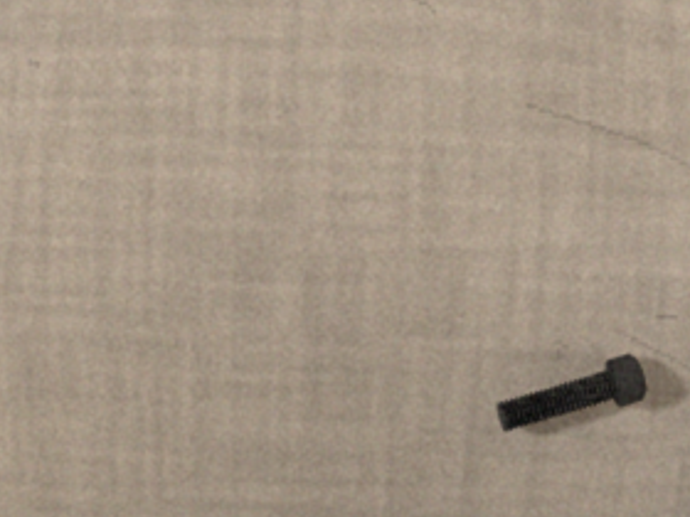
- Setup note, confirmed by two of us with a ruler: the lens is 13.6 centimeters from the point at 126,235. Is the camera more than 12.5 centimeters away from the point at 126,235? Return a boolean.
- True
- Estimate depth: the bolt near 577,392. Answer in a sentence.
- The distance between the lens and the bolt near 577,392 is 13.3 centimeters.
